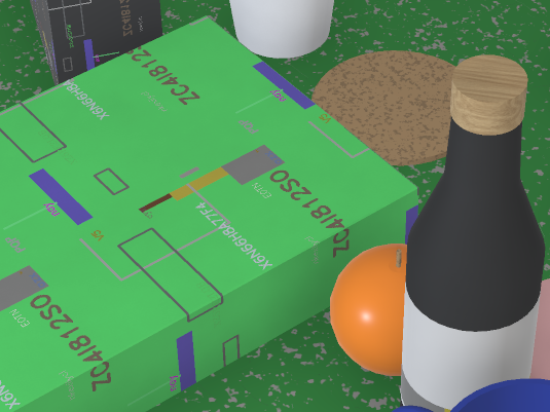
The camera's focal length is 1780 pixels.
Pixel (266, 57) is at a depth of 110 centimetres.
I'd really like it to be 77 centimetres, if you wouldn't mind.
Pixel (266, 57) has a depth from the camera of 110 centimetres.
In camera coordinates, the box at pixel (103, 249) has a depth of 90 centimetres.
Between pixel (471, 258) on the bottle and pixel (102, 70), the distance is 33 centimetres.
